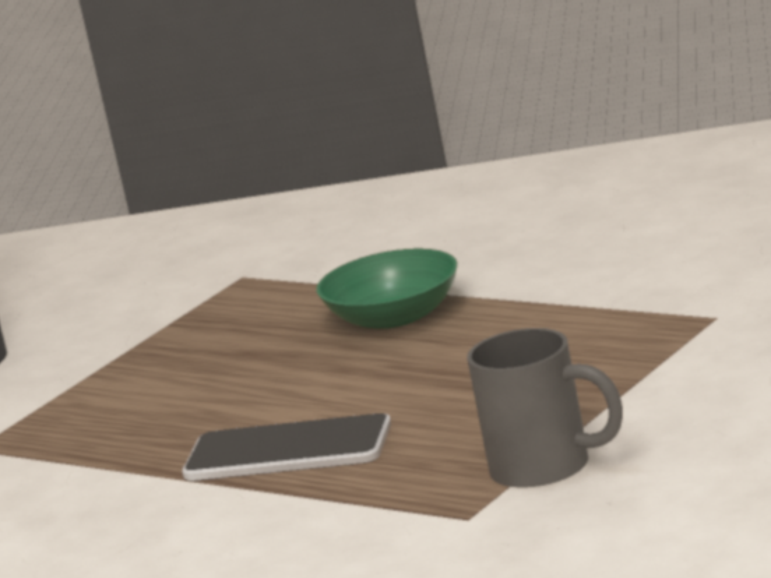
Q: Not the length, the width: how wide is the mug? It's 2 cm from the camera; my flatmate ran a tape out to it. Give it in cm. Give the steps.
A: 2 cm can't be right, so I'll go by the picture.
Distance from the camera ≈ 198.4 cm
Endpoints: (479, 417), (616, 390)
Size in pixels = sqrt((616 - 479)^2 + (417 - 390)^2) = 140 px
Focal length ≈ 3000 px
True size = distance from the camera * size in pixels / focal length = 198.4 * 140 / 3000 = 9.3 cm
